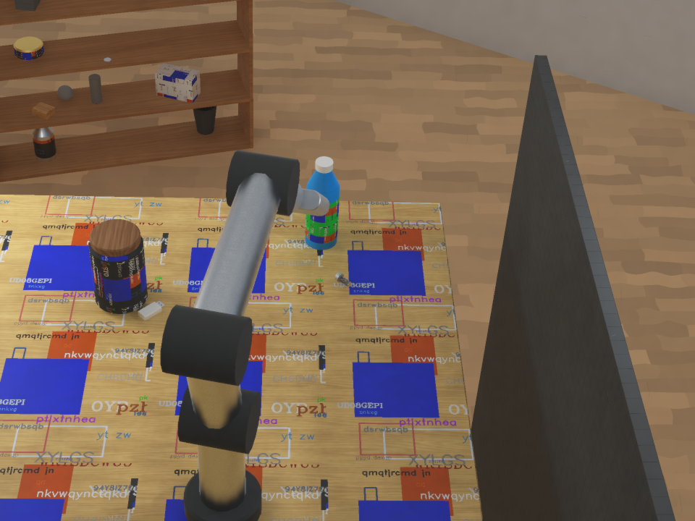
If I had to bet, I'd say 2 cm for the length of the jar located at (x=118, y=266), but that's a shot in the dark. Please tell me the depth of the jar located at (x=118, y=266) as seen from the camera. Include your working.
True size ≈ 15.6 cm
Endpoints: (113, 219), (123, 313)
Size in pixels = √((123 − 113)² + (313 − 219)²) = 95 px
Focal length ≈ 1230 px
Distance = focal length × true size / size in pixels = 1230 × 15.6 / 95 = 202.0 cm
